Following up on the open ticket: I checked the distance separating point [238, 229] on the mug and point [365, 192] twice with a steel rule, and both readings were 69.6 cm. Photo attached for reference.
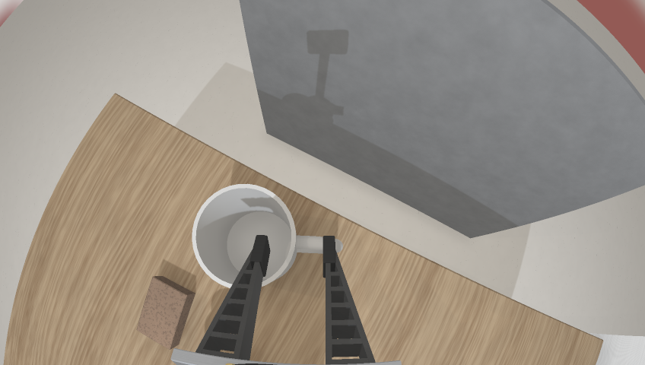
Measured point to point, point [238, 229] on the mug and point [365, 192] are 69.6 cm apart.
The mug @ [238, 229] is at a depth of 23.1 cm.
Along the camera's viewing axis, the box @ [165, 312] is 18.7 cm out.
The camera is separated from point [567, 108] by 27.6 cm.
